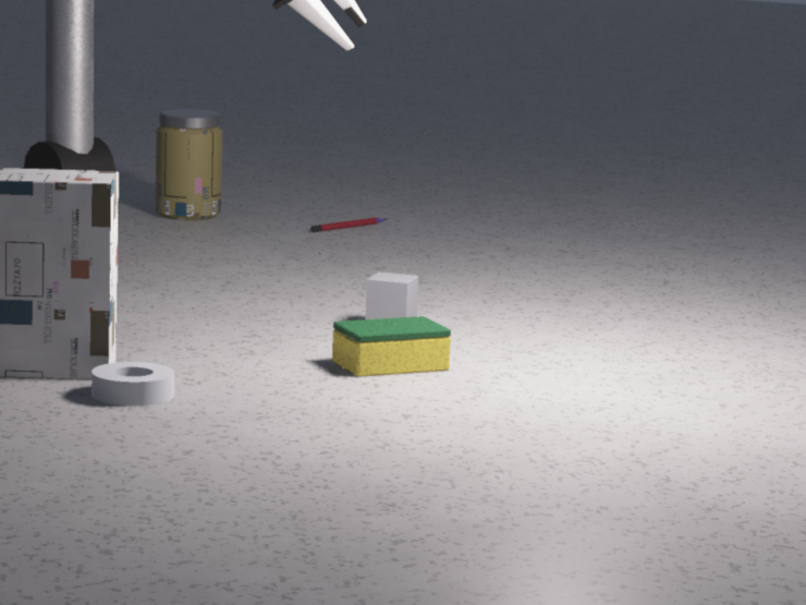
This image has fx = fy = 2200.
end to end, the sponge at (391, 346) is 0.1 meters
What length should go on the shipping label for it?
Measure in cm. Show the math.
Actual size = 10.0 cm (as stated)
No estimate is needed, so the answer is 10.0 cm.
